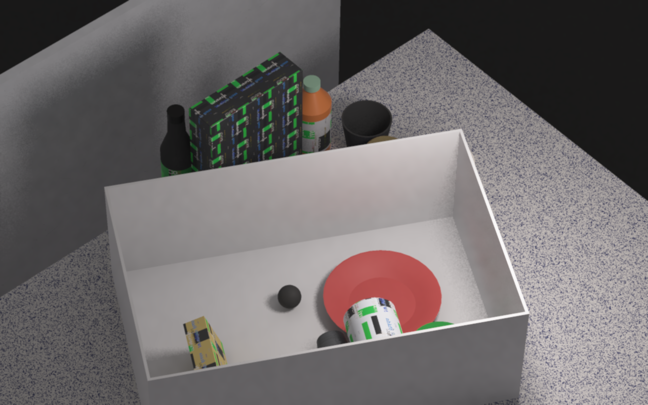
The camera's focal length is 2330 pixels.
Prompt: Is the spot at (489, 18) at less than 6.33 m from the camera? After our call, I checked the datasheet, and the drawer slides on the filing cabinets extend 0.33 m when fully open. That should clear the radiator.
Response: yes

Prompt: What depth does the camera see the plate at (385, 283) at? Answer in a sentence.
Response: It's roughly 3.93 m from the lens.

